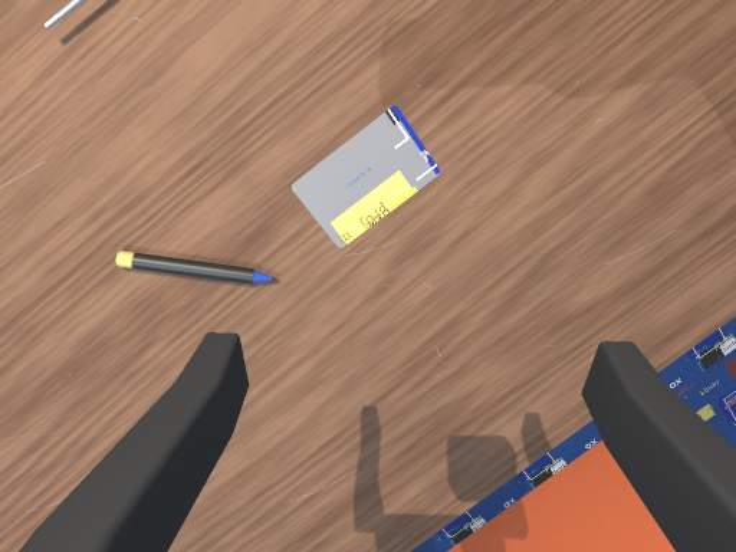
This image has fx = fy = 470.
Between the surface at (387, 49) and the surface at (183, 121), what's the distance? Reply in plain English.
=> Straight-line distance, the surface at (387, 49) to the surface at (183, 121): 13.3 centimeters.
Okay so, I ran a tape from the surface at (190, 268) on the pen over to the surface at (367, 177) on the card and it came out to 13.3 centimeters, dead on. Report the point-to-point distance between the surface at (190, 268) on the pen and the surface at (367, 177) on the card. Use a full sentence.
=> The surface at (190, 268) on the pen and the surface at (367, 177) on the card are 13.3 centimeters apart.
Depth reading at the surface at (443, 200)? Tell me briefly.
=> The depth at the surface at (443, 200) is 33.2 centimeters.
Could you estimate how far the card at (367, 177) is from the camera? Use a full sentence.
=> The range from the camera to the card at (367, 177) is 32.1 centimeters.
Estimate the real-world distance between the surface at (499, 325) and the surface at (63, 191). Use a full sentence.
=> The straight-line distance between the surface at (499, 325) and the surface at (63, 191) is 31.7 centimeters.
